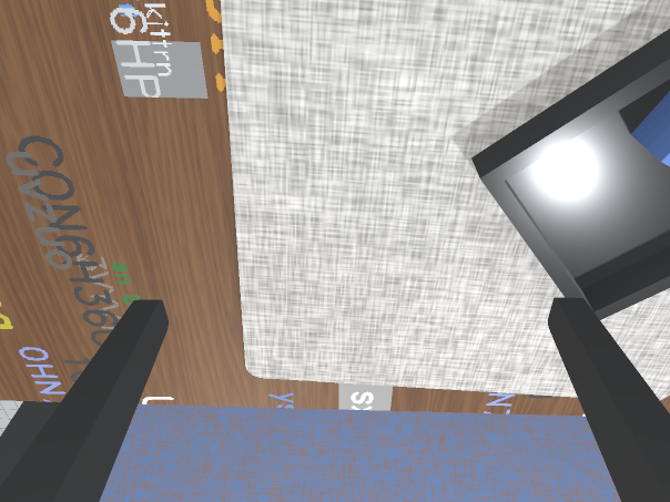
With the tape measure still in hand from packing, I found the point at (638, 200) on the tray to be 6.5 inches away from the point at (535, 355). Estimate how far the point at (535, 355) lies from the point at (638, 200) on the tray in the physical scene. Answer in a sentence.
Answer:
It comes to 6.5 inches.
